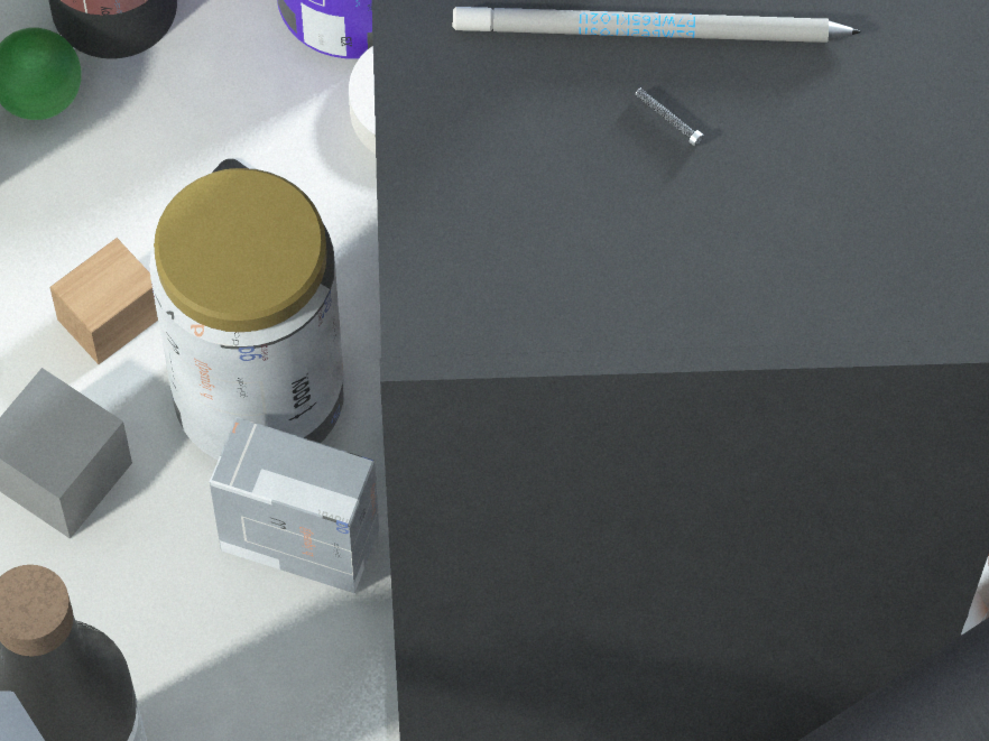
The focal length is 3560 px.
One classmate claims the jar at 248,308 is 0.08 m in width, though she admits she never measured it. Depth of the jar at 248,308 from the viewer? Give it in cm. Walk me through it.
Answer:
Physical size ≈ 7.5 cm
Edges: (159, 324), (336, 295)
Apparent size = √((336 - 159)² + (324 - 295)²) = 179 px
Distance from the camera = focal length × physical size / apparent size = 3560 × 7.5 / 179 = 149.2 cm
